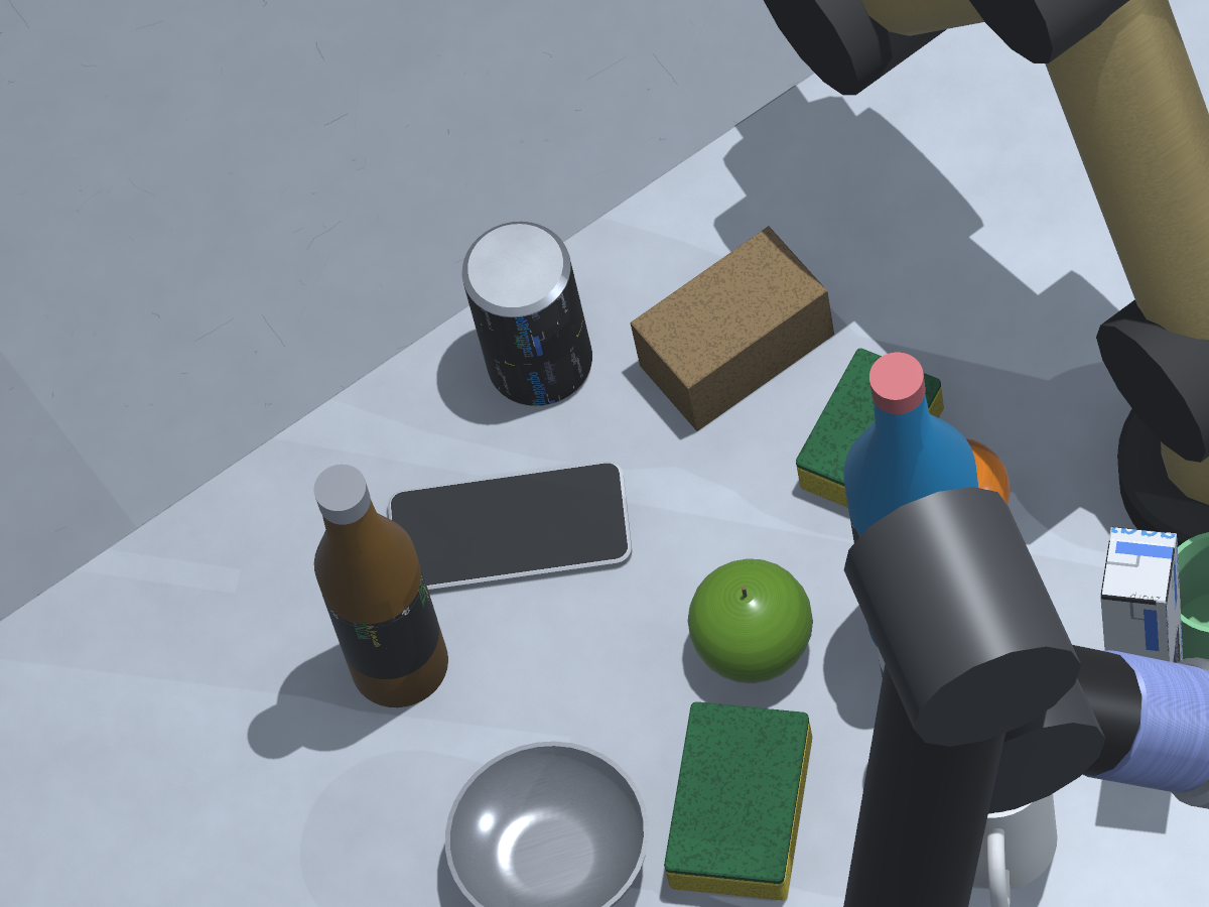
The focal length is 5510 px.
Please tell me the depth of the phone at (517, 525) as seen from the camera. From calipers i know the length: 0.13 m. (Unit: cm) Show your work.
True size ≈ 13.0 cm (given)
Edge pixels: (413, 542), (627, 511)
Apparent size = √((627 − 413)² + (542 − 511)²) = 216 px
Depth = focal length × true size / apparent size = 5510 × 13.0 / 216 = 331.6 cm
